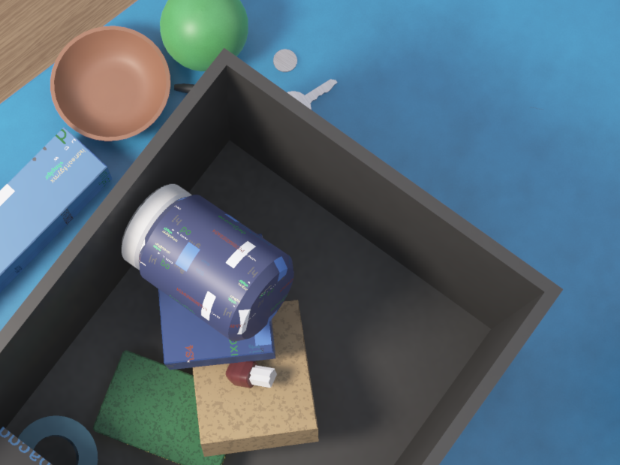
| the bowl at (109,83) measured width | 9 centimeters |
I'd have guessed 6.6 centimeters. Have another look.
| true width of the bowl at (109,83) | 9 centimeters |
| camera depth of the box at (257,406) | 85.4 centimeters |
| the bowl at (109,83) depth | 95.7 centimeters |
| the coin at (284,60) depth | 96.3 centimeters |
